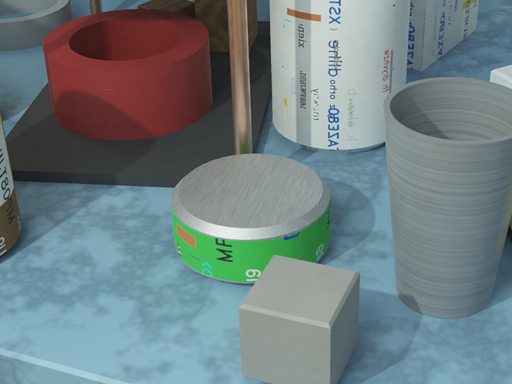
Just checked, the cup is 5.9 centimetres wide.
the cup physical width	5.9 centimetres
